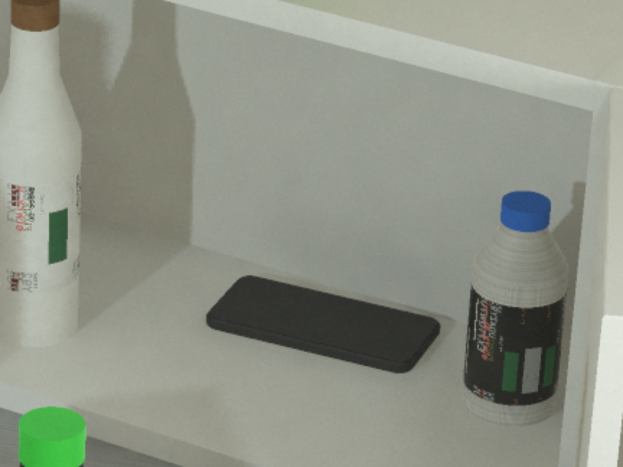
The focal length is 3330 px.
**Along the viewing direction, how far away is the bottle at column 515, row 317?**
Around 2.03 m.

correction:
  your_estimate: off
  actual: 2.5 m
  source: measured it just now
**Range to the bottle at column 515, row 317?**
2.5 m from the camera.

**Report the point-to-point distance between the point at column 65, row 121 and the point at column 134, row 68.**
Straight line: 0.2 m.

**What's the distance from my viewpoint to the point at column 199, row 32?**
2.69 m from the camera.

